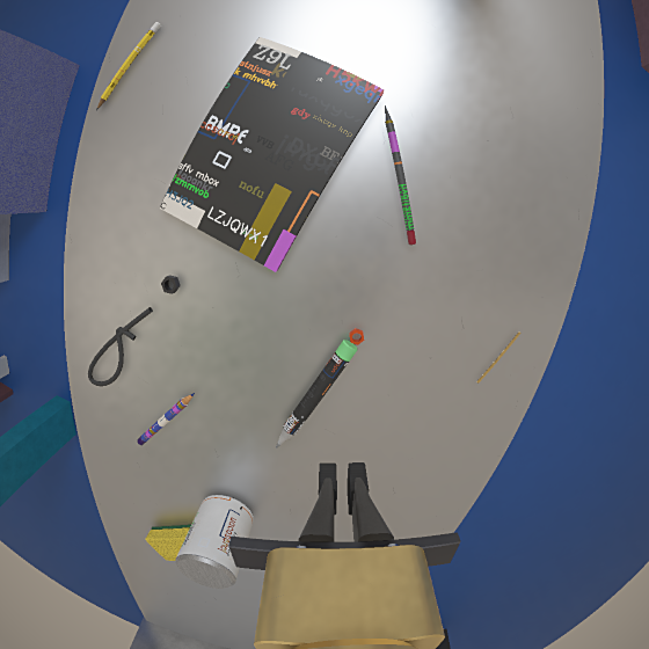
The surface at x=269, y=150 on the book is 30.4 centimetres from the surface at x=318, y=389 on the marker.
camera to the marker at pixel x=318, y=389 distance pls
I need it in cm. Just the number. 41.8
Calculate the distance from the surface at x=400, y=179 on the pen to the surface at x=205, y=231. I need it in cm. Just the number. 24.3
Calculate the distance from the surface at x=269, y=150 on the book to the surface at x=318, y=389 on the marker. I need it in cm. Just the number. 30.4
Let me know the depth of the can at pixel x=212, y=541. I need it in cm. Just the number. 40.7
